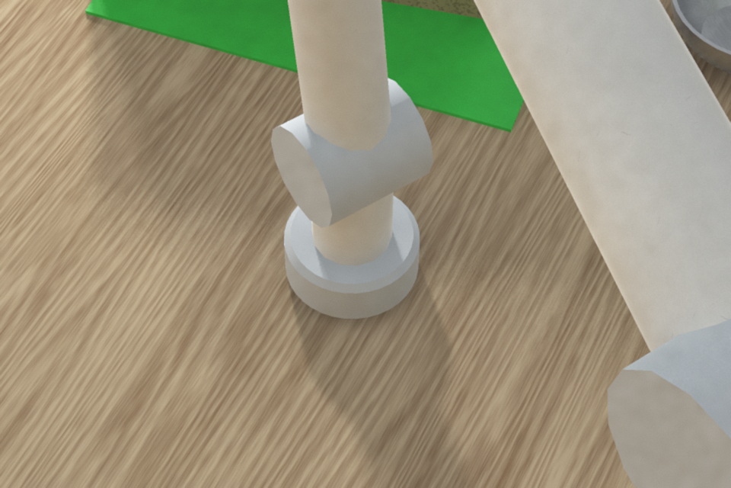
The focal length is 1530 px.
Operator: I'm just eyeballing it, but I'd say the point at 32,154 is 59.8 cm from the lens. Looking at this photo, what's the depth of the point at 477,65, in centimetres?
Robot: Roughly 104.3 cm
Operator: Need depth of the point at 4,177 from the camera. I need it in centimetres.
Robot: Roughly 98.6 cm
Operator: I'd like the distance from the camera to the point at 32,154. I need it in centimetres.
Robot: Roughly 99.8 cm
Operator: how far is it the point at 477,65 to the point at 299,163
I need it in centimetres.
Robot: Roughly 24.8 cm
